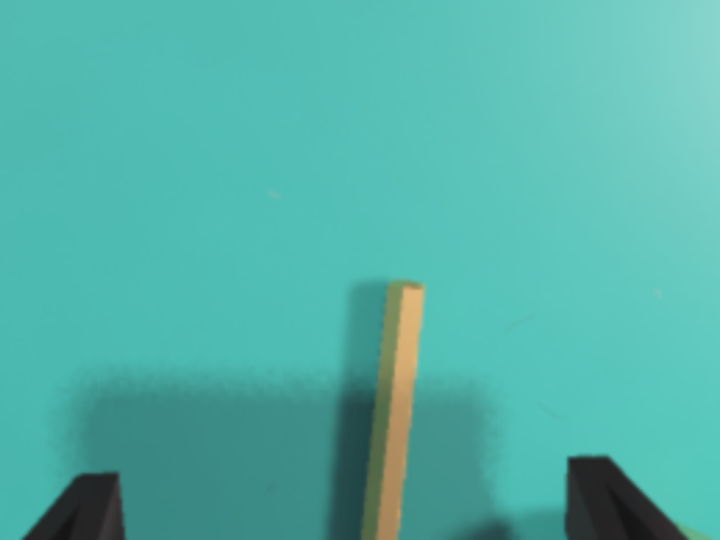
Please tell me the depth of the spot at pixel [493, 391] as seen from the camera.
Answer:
242mm.
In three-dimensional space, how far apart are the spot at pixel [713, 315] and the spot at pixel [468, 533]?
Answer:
The distance is about 58mm.
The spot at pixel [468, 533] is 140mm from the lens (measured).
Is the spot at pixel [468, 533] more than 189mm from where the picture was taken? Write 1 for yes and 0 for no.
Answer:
0
